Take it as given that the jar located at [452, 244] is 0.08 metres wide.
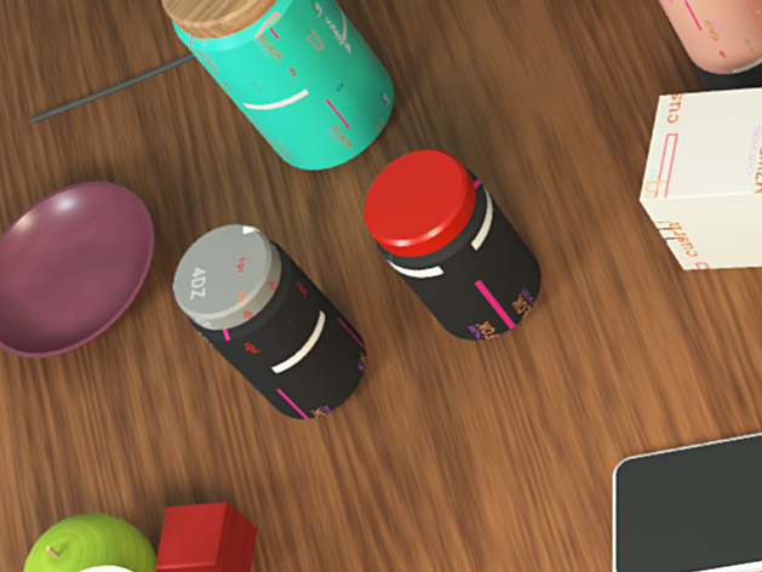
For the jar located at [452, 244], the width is 0.08 metres.
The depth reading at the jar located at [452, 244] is 1.52 metres.
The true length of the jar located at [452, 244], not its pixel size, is 0.14 metres.
